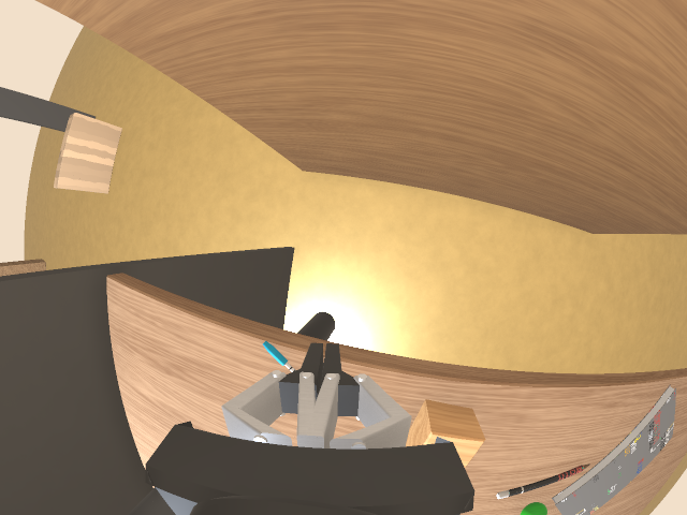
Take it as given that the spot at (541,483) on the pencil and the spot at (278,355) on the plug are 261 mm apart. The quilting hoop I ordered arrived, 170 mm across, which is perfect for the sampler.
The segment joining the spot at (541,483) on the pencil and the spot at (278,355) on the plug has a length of 261 mm.
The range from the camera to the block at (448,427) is 119 mm.
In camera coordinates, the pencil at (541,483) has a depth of 129 mm.
